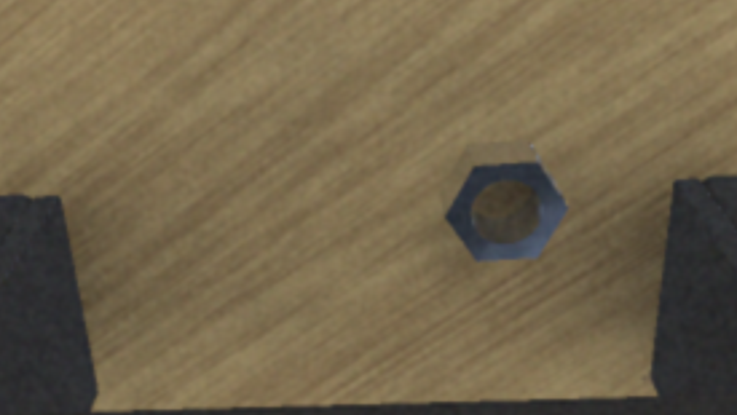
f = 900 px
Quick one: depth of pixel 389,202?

About 3.4 inches

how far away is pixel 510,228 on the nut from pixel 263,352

About 1.1 inches

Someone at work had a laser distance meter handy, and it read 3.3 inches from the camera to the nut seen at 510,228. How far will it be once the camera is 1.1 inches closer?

2.2 inches

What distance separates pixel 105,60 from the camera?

About 3.1 inches

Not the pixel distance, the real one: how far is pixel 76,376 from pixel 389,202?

About 1.3 inches

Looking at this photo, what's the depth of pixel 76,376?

About 3.4 inches

